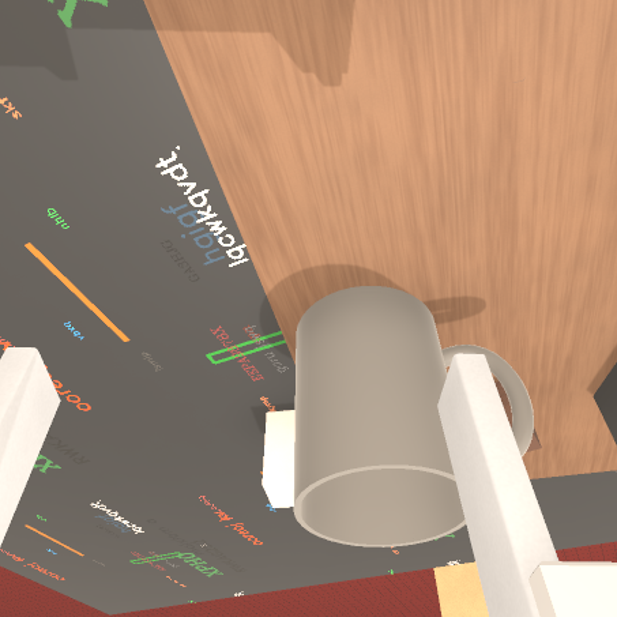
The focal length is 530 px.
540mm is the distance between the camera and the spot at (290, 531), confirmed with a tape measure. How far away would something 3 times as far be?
Going by the figure you gave, it's 1620mm.
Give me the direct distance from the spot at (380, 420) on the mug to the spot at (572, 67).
Straight line: 168mm.
